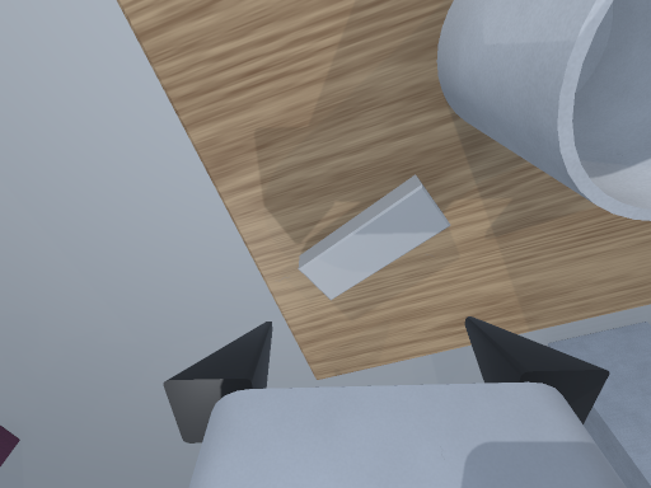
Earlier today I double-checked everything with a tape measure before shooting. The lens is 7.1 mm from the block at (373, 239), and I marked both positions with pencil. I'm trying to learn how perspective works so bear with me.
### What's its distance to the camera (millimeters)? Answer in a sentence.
7.1 mm can't be right. It looks like about 174 mm.

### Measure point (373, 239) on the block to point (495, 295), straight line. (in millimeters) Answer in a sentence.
It comes to 93 mm.

